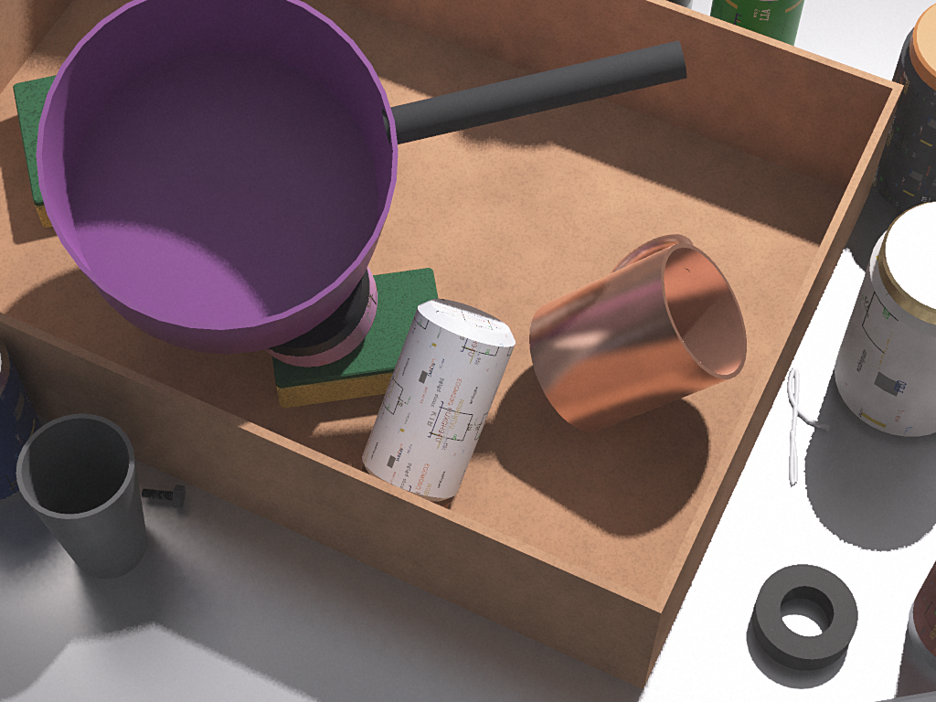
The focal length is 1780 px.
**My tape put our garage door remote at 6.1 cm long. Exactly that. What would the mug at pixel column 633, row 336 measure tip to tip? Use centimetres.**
13.4 cm

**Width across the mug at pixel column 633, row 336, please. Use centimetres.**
8.7 cm

